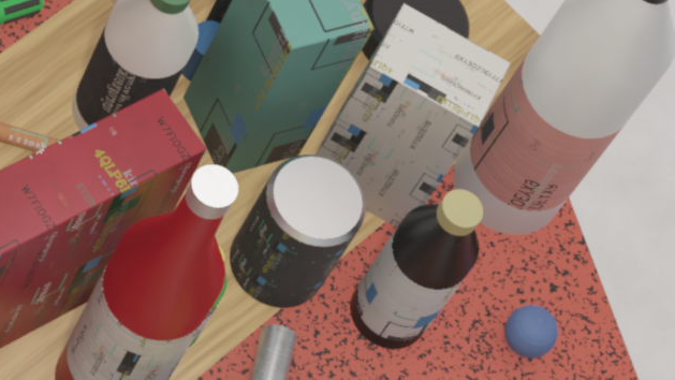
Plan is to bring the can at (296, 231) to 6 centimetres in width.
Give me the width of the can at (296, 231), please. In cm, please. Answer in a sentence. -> Edge to edge, the can at (296, 231) spans 7 centimetres.
